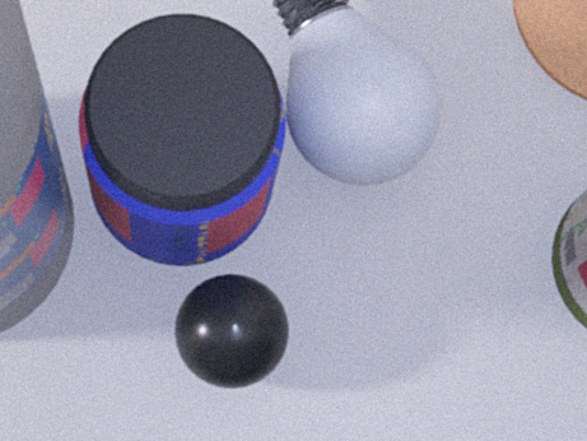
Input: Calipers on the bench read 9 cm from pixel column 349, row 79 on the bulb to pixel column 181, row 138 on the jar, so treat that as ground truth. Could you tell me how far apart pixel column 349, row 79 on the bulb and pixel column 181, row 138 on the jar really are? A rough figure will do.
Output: 9 cm
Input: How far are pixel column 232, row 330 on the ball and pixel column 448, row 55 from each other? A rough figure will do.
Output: 16 cm
